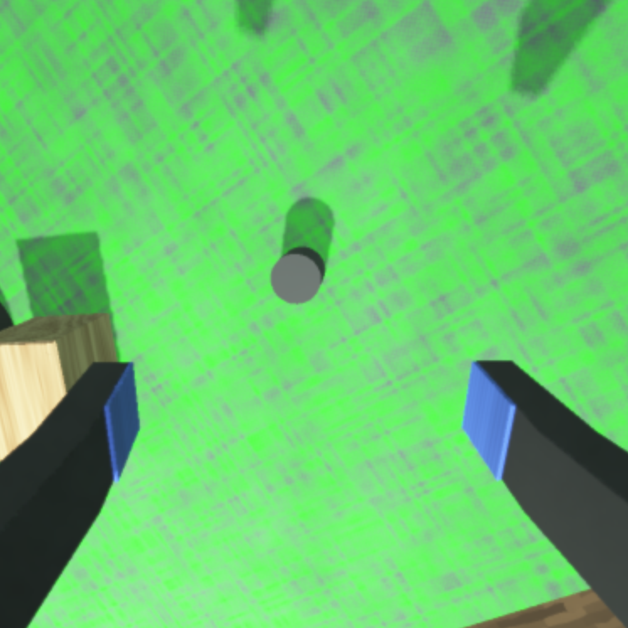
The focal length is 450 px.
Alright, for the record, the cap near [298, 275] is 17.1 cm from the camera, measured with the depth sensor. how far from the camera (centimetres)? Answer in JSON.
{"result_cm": 17.1}
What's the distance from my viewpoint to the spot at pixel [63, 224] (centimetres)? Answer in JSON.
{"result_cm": 19.6}
